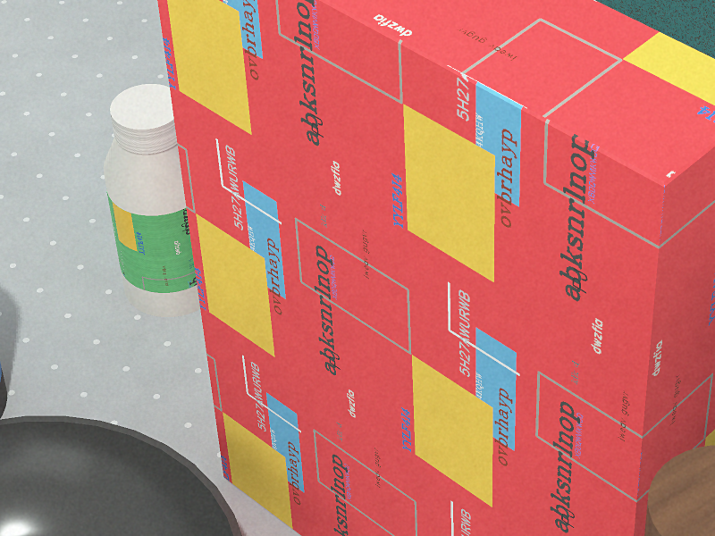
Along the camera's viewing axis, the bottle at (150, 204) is 0.807 m out.
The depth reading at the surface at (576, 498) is 0.601 m.
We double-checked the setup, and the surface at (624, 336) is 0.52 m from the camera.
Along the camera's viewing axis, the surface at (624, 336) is 0.52 m out.
